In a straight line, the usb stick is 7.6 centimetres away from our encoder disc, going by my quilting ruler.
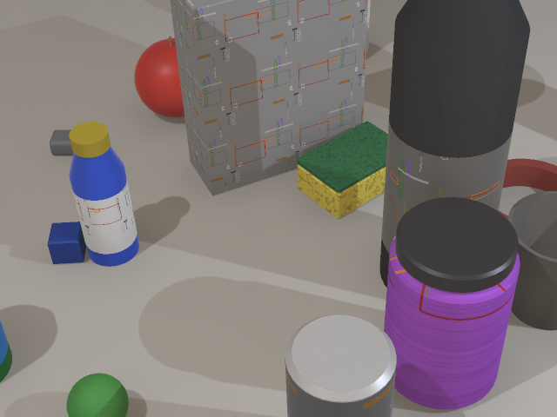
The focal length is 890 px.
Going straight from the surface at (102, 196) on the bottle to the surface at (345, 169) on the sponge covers 22 centimetres.
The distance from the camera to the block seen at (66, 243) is 74 centimetres.
